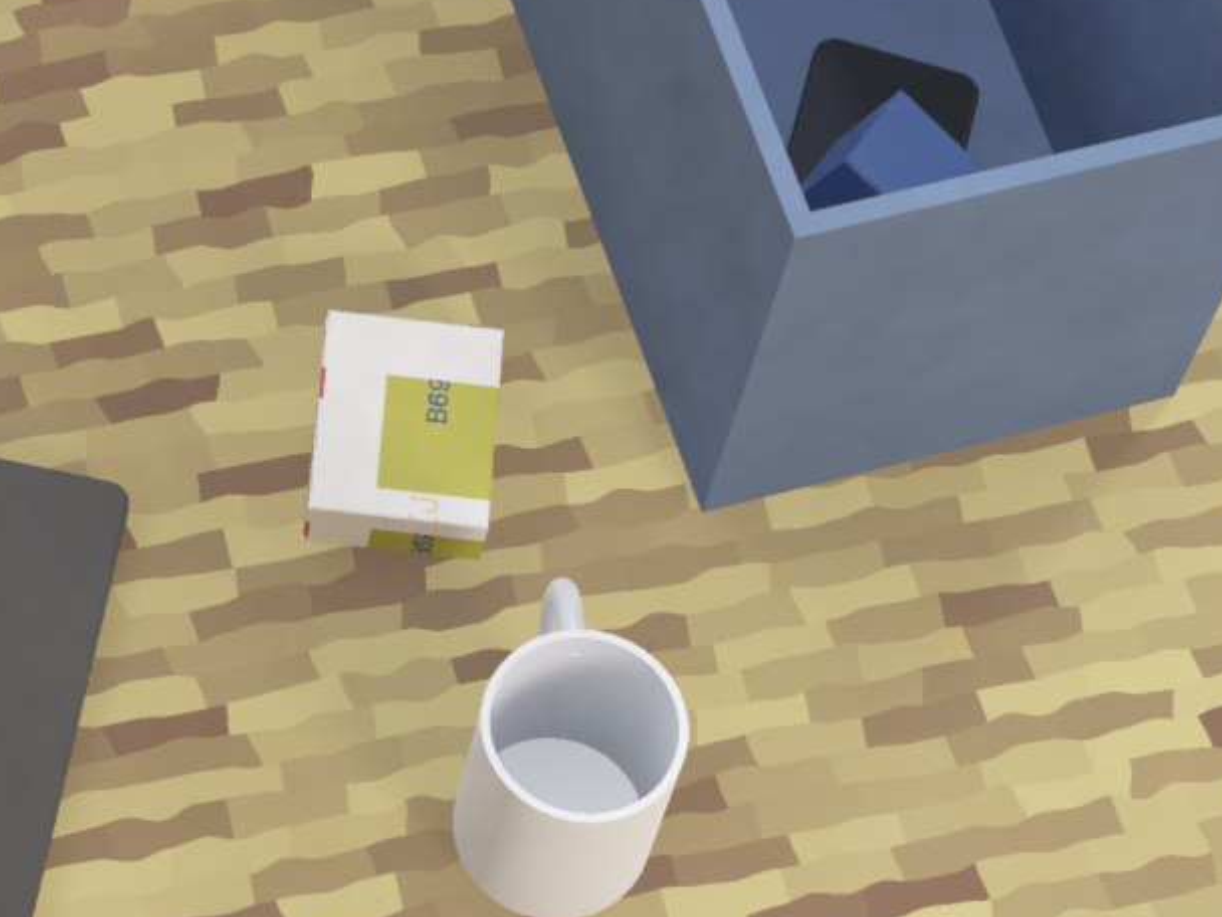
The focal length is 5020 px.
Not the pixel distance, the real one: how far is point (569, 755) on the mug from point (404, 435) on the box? 0.14m.
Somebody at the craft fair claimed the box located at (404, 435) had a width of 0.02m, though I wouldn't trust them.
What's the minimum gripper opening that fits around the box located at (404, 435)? 0.07m.
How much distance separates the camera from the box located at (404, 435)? 1.91m.
